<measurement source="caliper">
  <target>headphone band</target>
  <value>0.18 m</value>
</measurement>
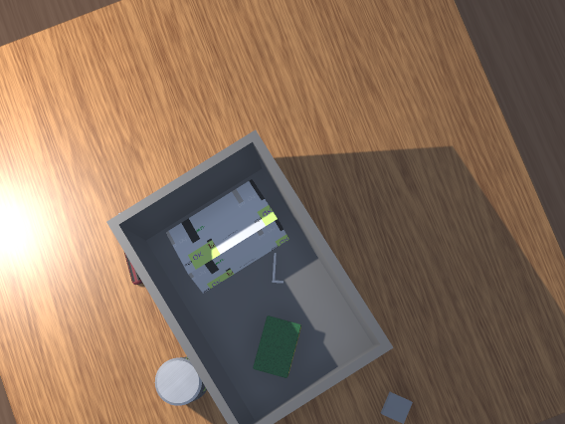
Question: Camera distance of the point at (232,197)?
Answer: 1.56 m

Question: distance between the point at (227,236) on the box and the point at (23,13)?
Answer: 1.32 m

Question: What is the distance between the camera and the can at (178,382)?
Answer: 1.48 m

